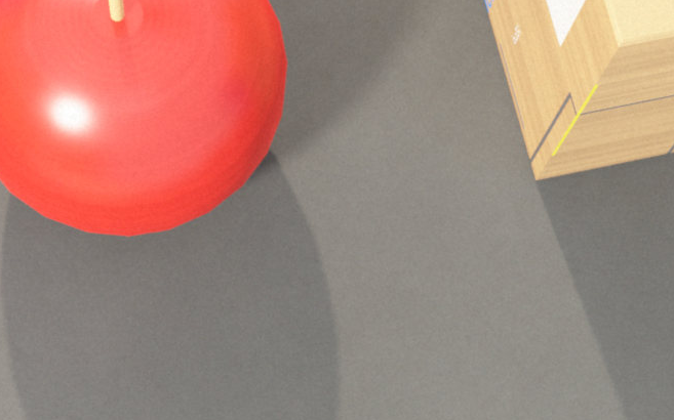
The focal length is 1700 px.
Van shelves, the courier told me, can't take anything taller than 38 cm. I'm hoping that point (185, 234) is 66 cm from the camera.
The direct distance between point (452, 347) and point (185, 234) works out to 6.1 cm.
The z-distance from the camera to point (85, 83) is 30.4 cm.
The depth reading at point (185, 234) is 35.7 cm.
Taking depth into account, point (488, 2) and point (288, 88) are 4.8 cm apart.
